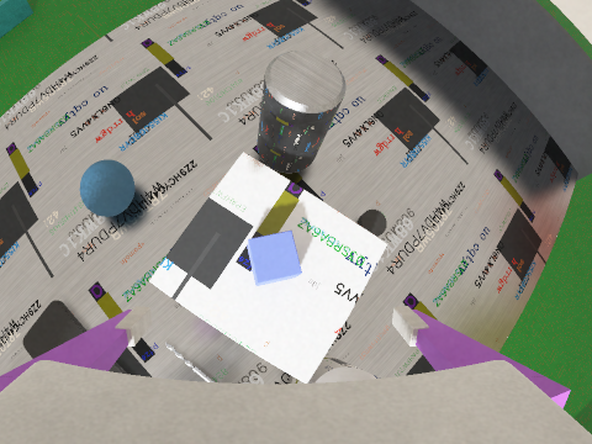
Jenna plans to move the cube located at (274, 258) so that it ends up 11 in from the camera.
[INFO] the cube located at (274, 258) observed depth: 8.4 in
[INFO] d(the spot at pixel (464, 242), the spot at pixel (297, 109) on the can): 10.4 in
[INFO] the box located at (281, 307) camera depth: 9.3 in
